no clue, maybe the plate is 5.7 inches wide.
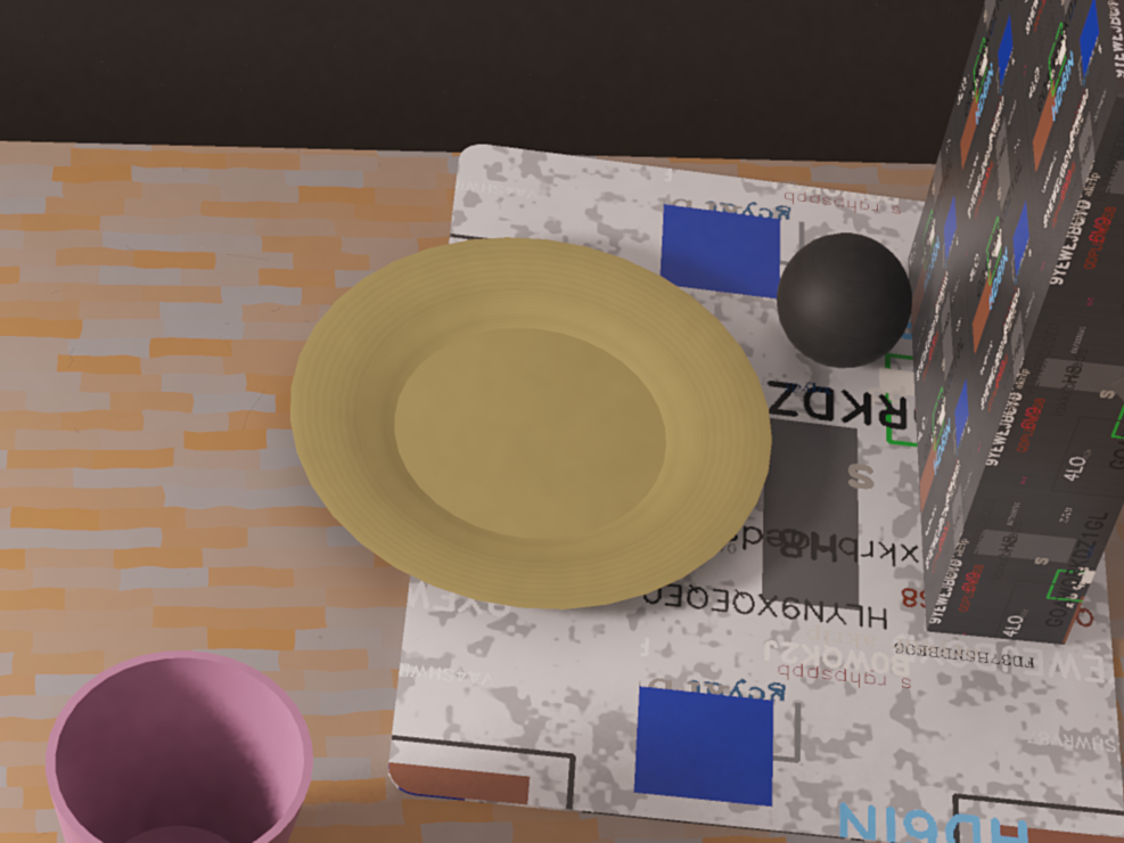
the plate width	7.5 inches
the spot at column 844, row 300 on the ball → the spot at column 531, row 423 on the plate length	5.4 inches
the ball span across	2.2 inches
